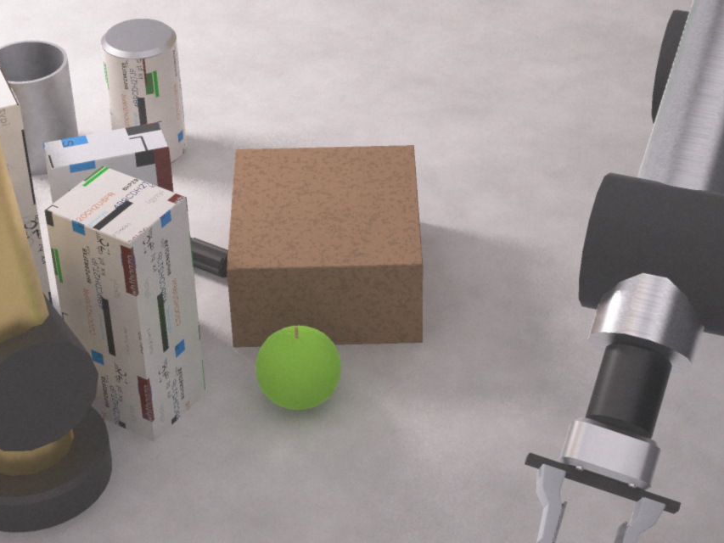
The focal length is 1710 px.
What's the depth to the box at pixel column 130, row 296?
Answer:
I'd say 1188mm.
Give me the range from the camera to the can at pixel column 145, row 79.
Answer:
Maybe 1490mm.
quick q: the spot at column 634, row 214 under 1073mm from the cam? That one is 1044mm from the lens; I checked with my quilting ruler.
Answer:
Yes.
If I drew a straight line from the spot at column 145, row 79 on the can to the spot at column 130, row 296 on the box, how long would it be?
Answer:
It comes to 342mm.
